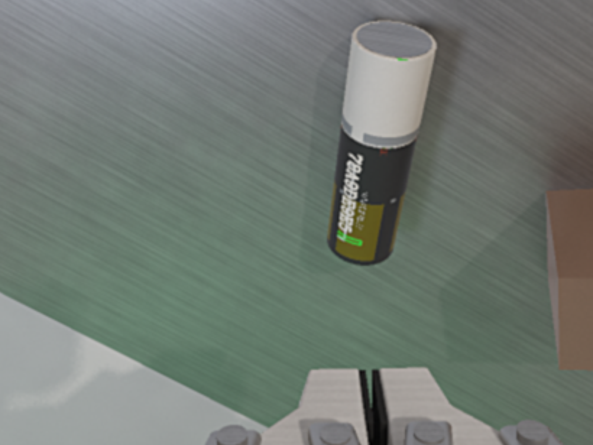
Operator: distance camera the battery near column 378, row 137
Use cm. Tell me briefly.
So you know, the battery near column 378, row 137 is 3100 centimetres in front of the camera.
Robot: That 3100 centimetres doesn't fit this picture. I'd estimate 17.1 centimetres.
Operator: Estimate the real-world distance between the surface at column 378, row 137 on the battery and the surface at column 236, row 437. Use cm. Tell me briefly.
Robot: Around 9.3 centimetres, point to point.
